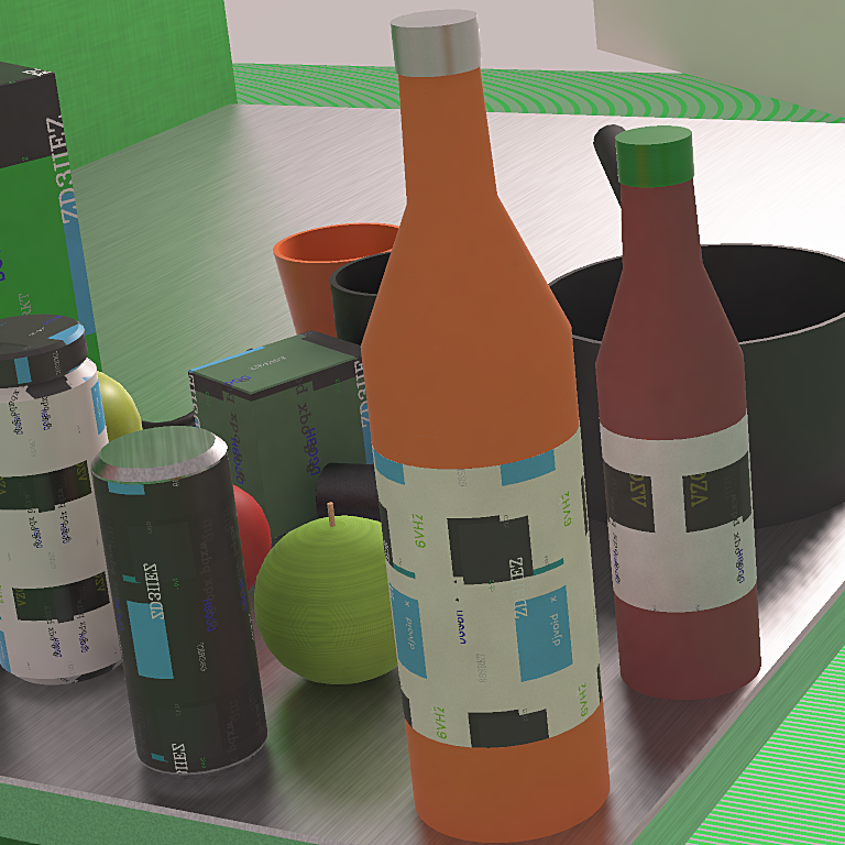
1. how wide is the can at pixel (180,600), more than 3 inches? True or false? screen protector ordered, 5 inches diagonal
False
